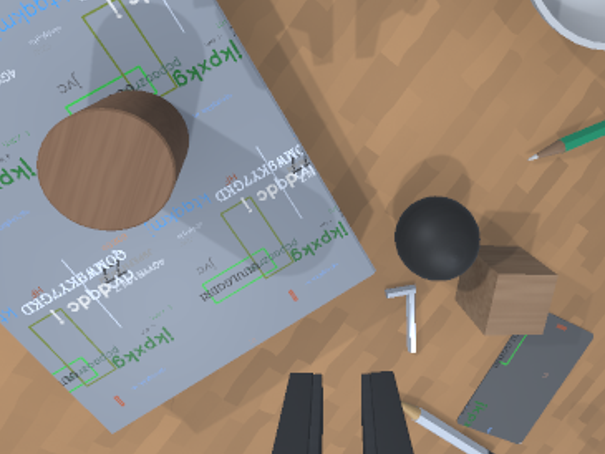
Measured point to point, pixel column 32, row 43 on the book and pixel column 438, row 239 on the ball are 17 centimeters apart.
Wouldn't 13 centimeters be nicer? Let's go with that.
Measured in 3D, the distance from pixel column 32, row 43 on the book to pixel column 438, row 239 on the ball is 17 centimeters.
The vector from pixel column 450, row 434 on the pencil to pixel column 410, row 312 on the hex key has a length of 9 centimeters.
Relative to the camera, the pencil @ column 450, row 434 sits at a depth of 29 centimeters.
